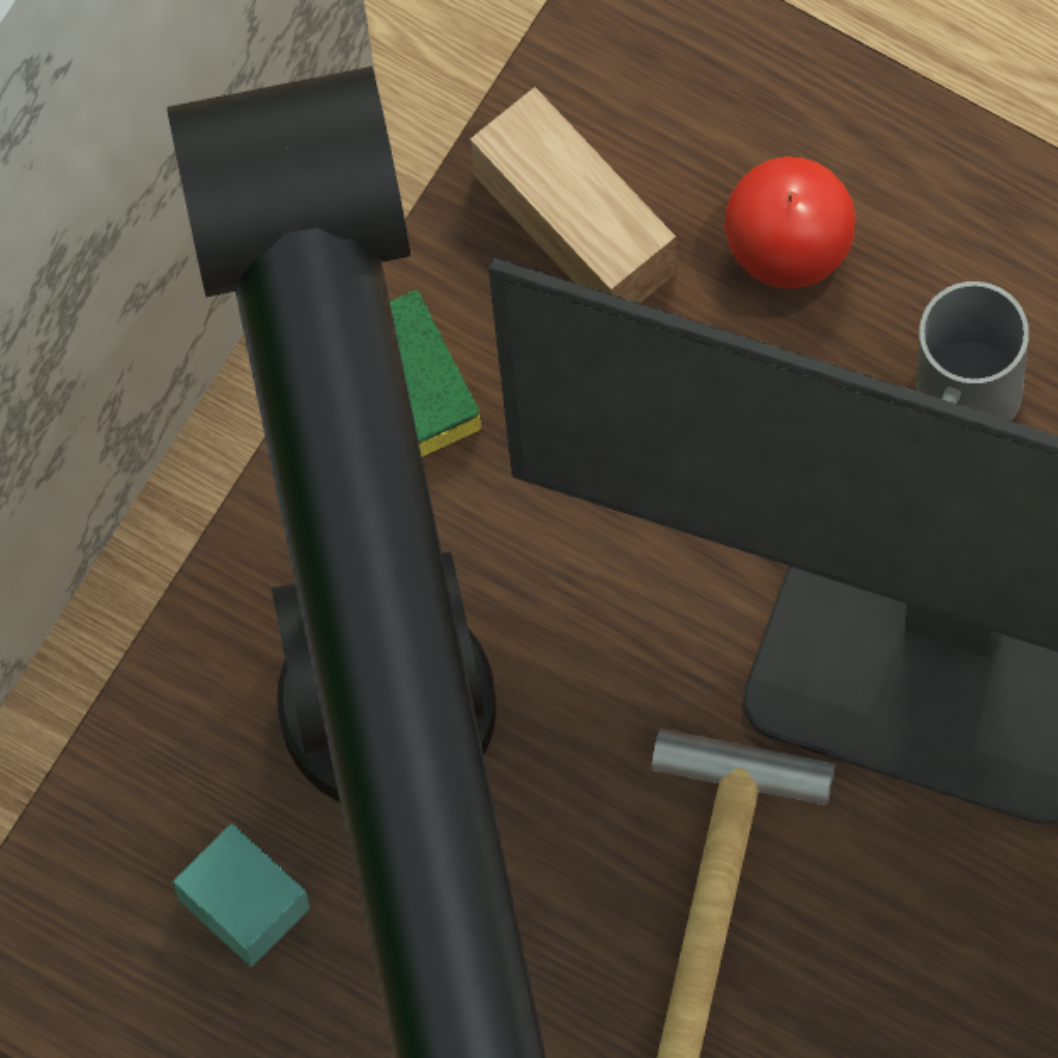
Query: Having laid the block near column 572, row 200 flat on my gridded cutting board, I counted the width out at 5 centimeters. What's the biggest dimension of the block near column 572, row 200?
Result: 11 centimeters
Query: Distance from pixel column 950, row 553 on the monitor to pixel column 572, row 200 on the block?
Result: 30 centimeters
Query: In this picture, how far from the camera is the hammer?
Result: 315 centimeters
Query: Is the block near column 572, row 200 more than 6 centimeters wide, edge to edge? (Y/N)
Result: N
